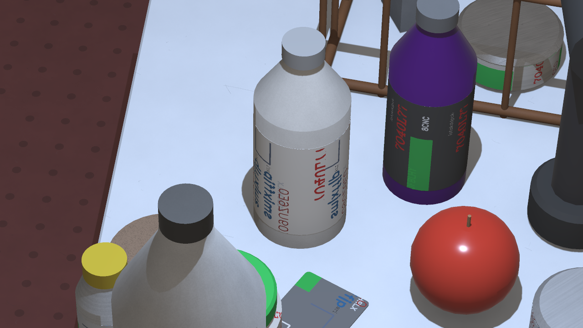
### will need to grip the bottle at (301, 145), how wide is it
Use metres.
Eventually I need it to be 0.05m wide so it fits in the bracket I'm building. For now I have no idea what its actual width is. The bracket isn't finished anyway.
0.07m

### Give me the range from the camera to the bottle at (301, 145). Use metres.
1.45m

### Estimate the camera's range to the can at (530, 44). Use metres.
1.64m

